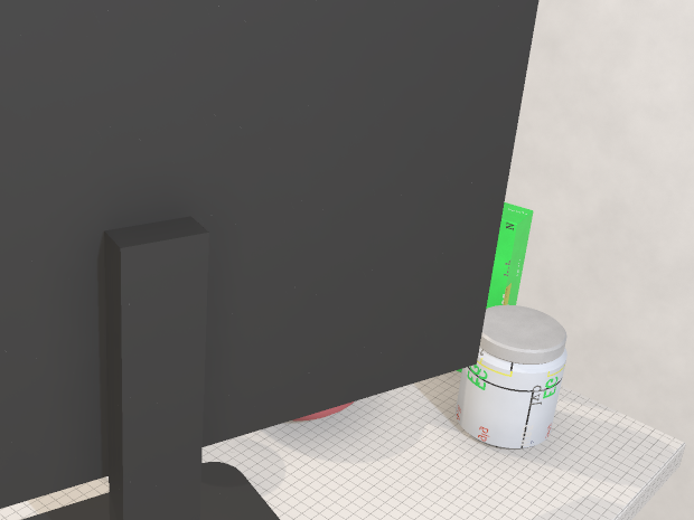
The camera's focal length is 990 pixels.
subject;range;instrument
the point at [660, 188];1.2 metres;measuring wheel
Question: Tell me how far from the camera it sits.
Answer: 1.2 metres.

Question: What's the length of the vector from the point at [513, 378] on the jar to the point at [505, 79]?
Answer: 0.281 metres.

